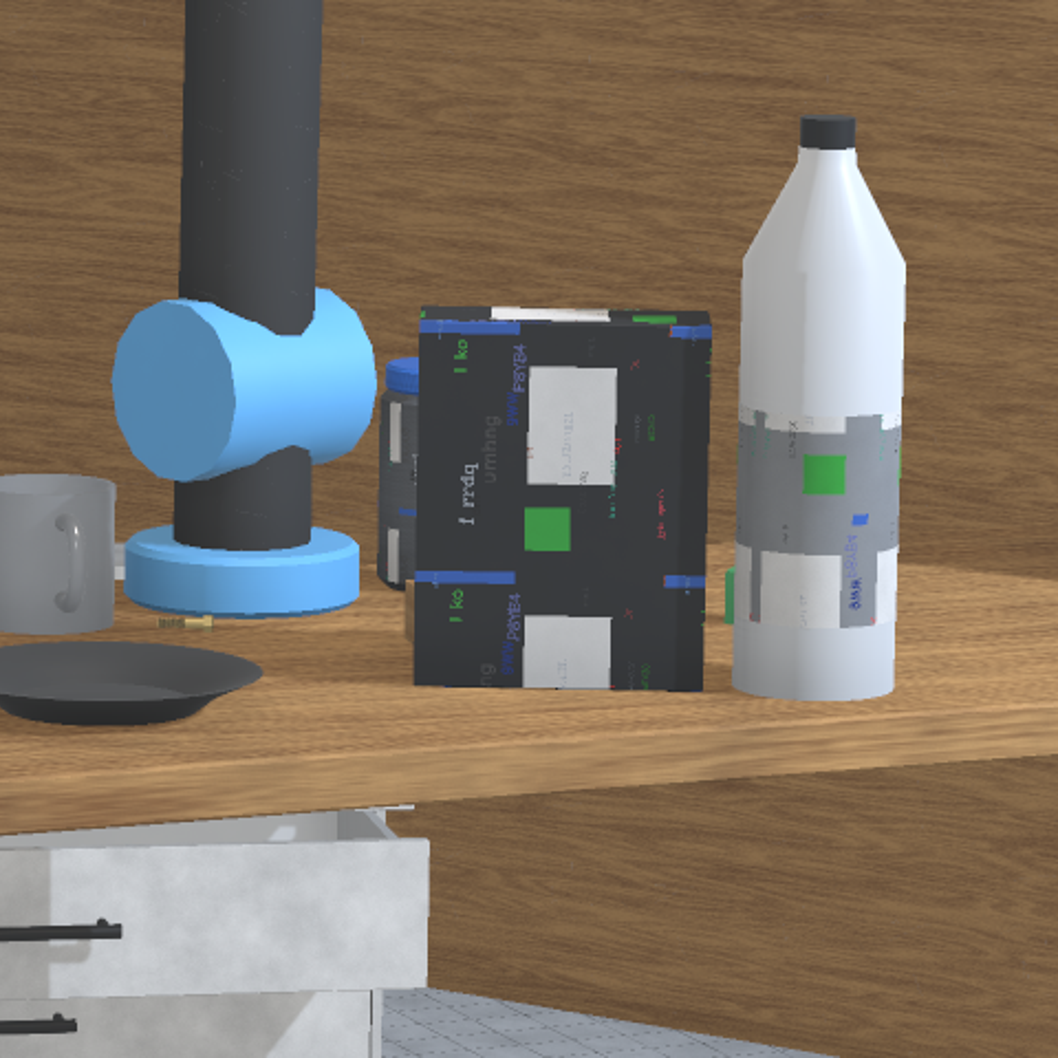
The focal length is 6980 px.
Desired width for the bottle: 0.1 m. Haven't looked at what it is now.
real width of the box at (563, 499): 0.16 m
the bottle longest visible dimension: 0.31 m
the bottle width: 0.09 m
